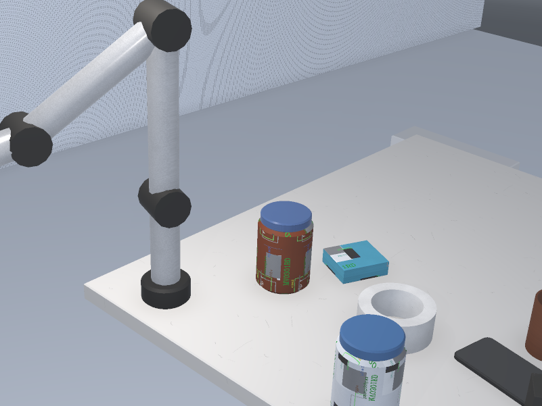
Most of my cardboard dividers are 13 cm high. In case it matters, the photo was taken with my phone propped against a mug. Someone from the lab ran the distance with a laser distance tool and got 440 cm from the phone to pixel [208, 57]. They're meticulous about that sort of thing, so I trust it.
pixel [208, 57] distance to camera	440 cm
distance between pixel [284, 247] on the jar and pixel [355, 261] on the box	15 cm
